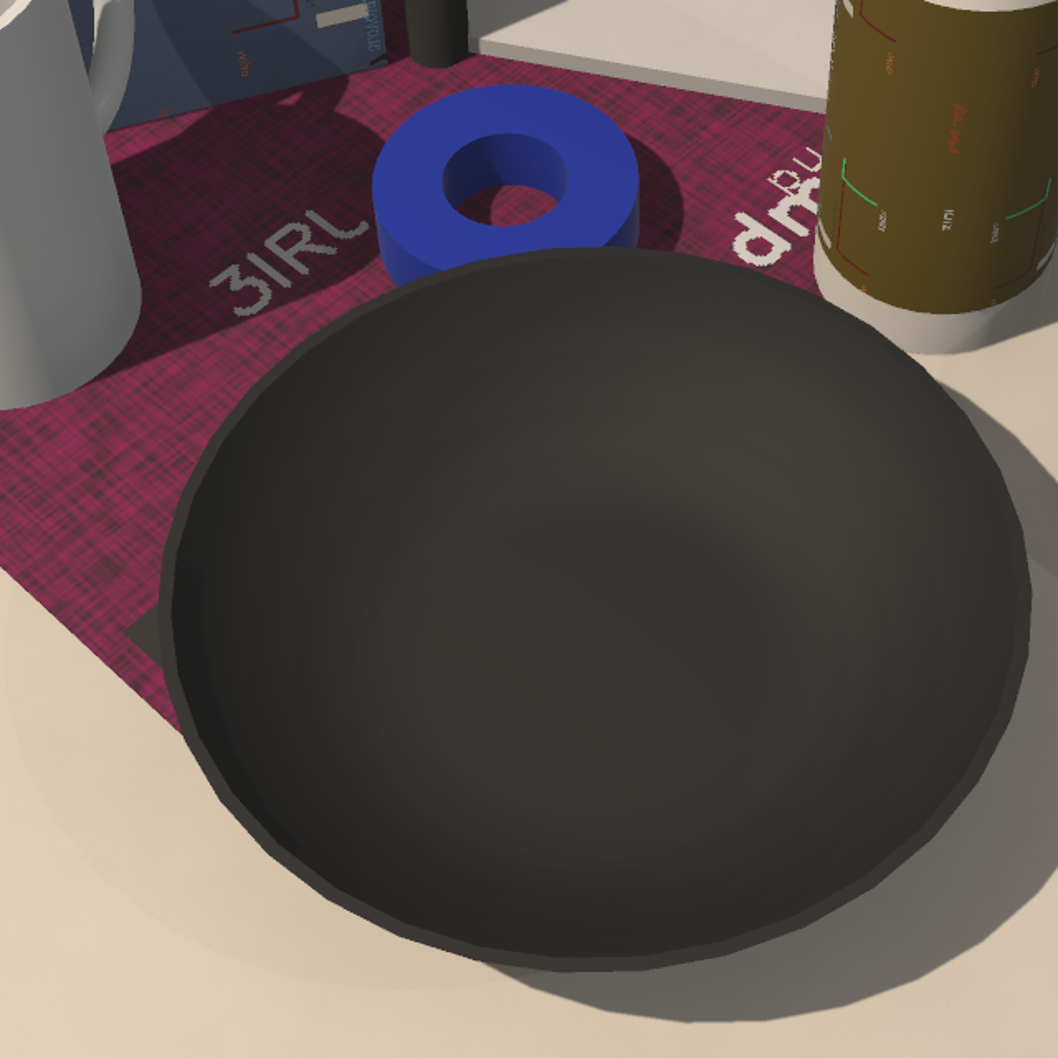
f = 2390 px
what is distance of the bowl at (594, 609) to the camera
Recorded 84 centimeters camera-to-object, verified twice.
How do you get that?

Depth = 84.0 cm (given)
So the depth is 84.0 cm.
